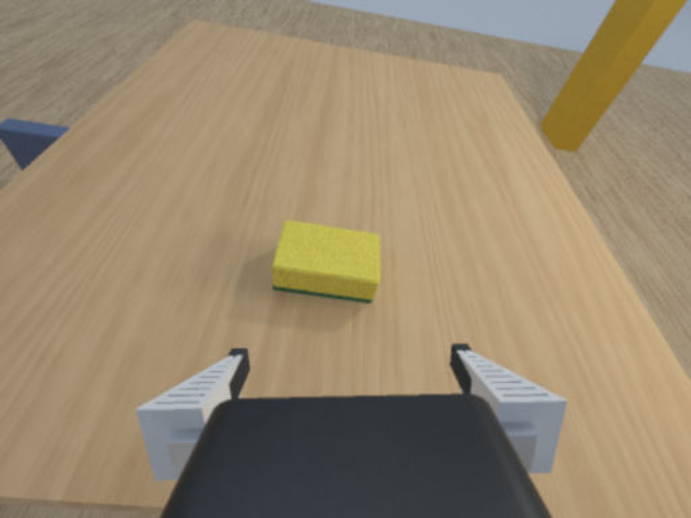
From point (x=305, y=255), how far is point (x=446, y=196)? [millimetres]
244 mm
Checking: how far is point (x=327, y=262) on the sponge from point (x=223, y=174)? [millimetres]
208 mm
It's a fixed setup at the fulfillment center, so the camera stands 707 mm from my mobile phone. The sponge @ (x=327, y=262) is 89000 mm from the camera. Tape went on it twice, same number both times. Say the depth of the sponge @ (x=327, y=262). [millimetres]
I think there's been a mix-up: it looks like 313 mm, not 89000 mm.
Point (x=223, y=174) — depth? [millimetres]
428 mm
